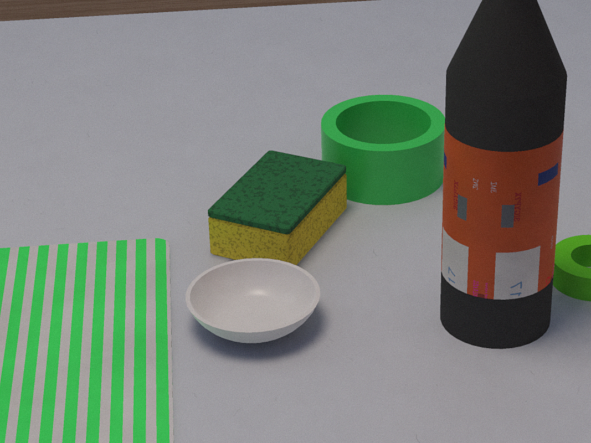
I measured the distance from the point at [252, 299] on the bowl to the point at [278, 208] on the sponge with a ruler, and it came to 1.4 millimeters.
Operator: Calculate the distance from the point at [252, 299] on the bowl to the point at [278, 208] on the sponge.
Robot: I think there's been a mix-up: it looks like 78 millimeters, not 1.4 millimeters.
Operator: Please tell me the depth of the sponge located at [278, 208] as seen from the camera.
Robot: around 1128 millimeters
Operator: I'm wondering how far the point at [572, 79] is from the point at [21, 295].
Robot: around 562 millimeters
